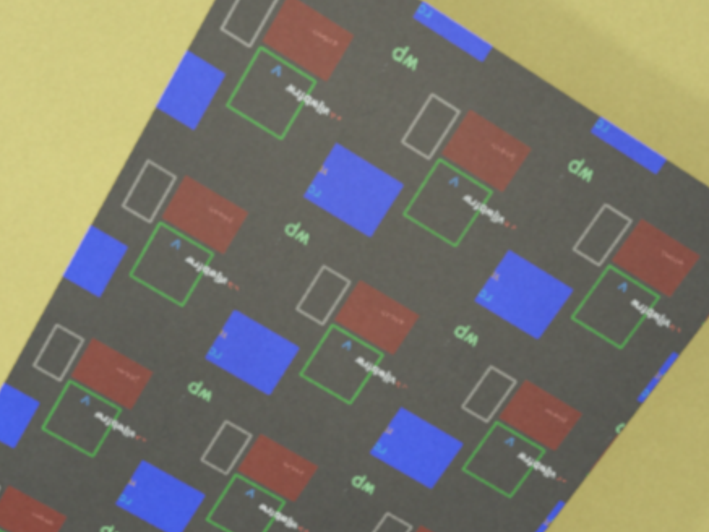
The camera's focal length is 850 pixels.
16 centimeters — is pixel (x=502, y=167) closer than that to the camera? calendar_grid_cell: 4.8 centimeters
no
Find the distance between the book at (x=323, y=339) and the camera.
about 23.9 centimeters
